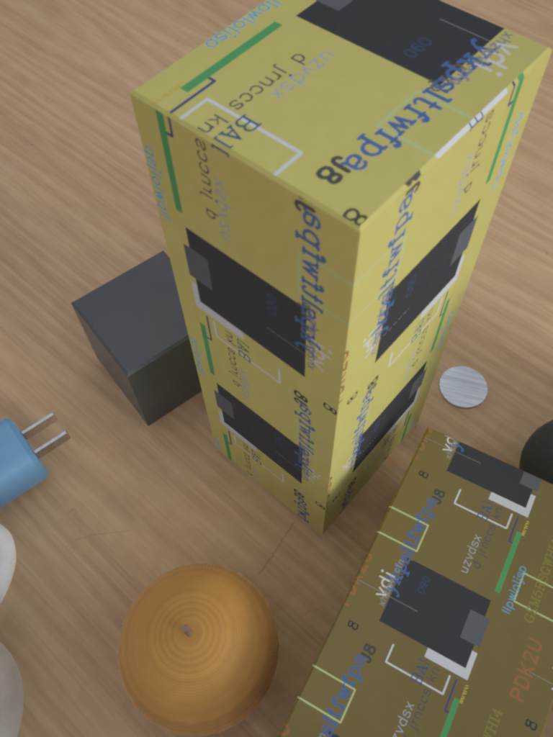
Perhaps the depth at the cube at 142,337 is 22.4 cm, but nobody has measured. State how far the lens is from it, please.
Approx. 30.3 cm.

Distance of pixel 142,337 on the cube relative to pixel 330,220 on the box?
Approx. 18.1 cm.

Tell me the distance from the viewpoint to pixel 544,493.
Approx. 24.9 cm.

